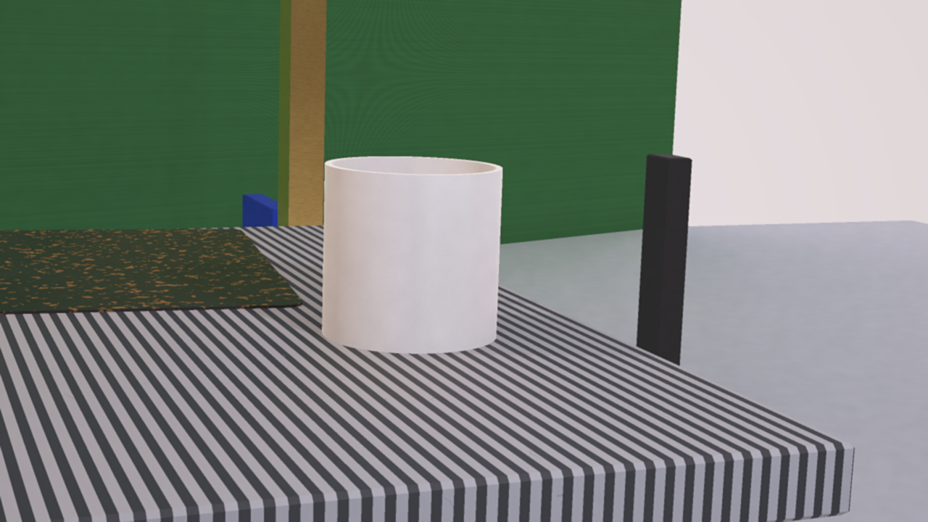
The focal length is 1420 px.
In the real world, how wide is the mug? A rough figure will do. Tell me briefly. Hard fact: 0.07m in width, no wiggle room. 0.07m
